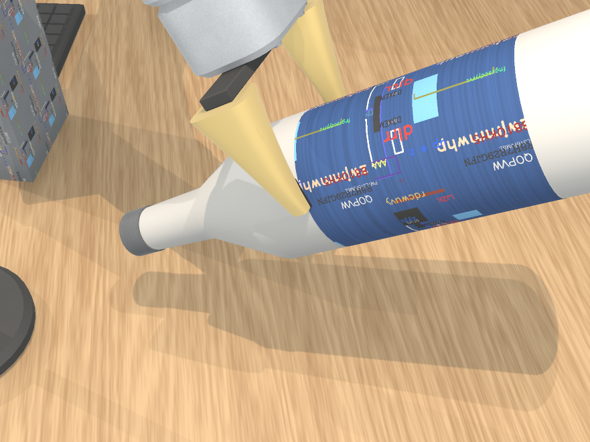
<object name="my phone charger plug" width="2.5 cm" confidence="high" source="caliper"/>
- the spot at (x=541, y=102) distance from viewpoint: 27.8 cm
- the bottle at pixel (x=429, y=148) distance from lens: 30.4 cm
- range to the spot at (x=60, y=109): 65 cm
